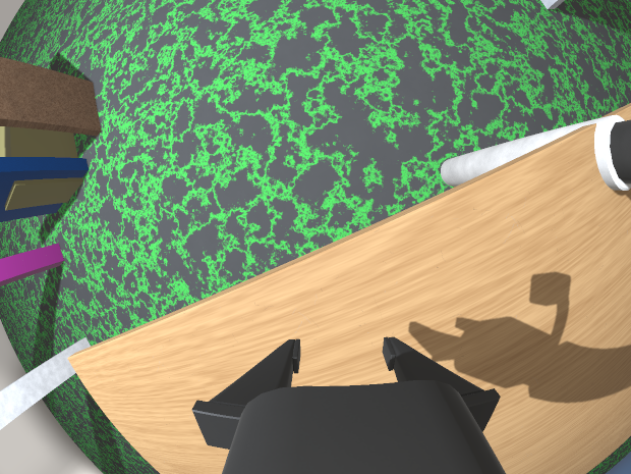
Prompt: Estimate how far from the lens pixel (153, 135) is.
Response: 86.7 cm

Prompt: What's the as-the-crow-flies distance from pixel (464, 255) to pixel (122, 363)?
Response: 47.4 cm

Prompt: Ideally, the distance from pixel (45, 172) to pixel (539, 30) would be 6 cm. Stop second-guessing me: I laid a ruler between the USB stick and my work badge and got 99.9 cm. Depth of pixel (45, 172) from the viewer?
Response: 69.4 cm

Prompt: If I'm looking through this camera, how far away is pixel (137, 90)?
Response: 84.4 cm

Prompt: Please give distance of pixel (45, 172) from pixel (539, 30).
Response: 215.6 cm

